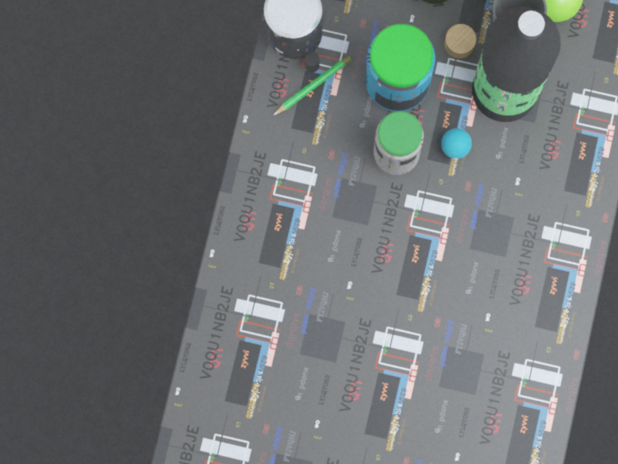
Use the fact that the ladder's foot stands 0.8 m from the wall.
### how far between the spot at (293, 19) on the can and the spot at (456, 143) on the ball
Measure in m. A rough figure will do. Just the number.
0.3

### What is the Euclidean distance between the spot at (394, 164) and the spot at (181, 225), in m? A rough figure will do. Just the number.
1

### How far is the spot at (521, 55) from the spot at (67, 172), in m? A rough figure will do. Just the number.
1.3

